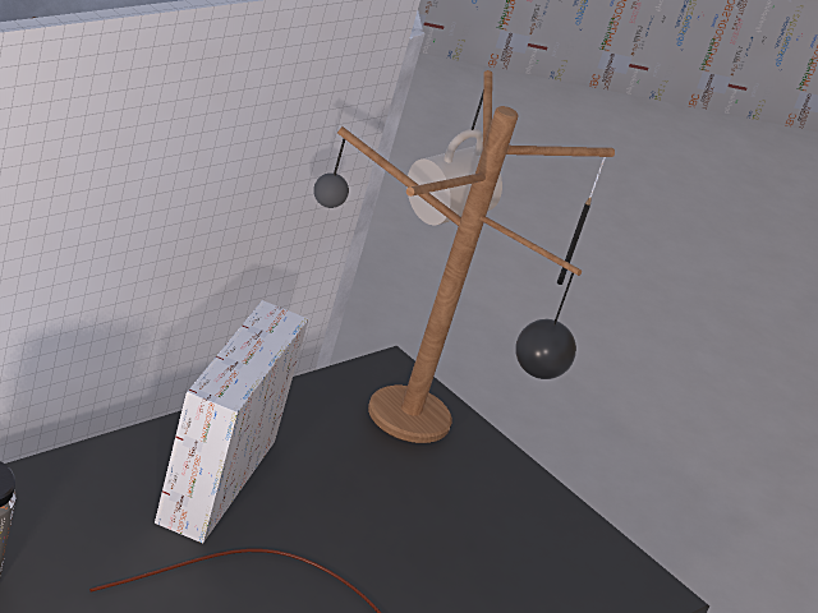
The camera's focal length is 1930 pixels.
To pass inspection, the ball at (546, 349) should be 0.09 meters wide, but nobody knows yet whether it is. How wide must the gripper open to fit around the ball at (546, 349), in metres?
It measures about 0.06 meters.
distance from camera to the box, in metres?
Looks like 1.92 meters.
